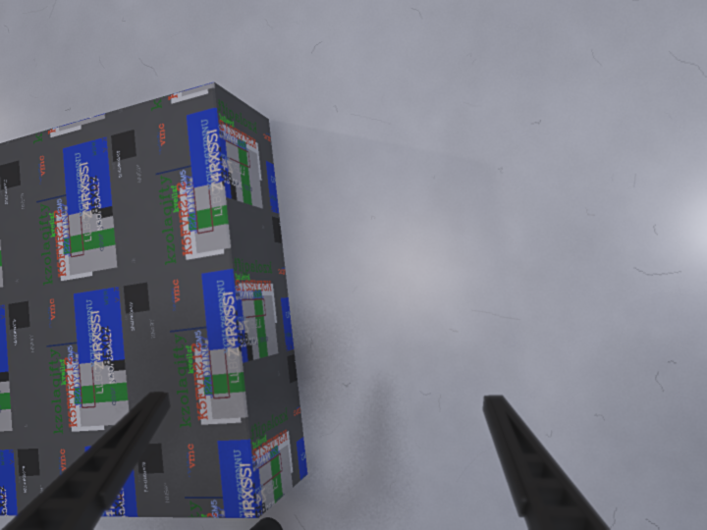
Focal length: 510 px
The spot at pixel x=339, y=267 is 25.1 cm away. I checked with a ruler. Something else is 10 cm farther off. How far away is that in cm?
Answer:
35.1
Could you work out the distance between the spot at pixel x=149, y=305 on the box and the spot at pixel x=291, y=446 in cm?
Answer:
9.1
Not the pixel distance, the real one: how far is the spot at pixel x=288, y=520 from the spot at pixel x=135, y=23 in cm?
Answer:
28.9
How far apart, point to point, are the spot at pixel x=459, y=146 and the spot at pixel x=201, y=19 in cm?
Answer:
16.3
